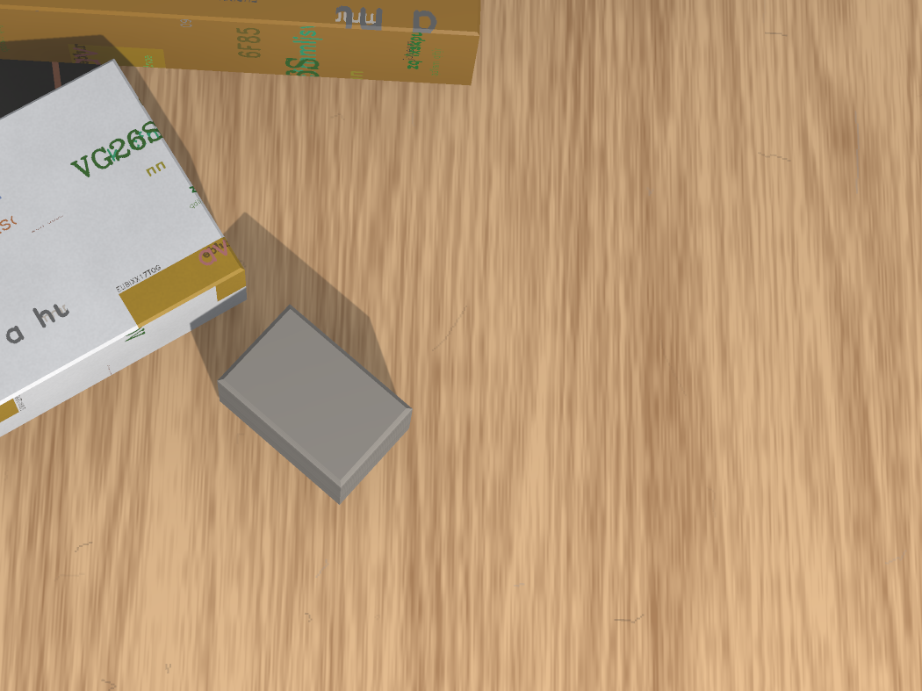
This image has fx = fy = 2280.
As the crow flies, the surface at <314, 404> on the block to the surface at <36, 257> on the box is 8.2 centimetres.
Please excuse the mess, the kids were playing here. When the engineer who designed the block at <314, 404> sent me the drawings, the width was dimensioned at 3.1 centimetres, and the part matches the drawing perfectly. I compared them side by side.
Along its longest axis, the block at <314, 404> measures 4.5 centimetres.
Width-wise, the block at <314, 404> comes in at 3.1 centimetres.
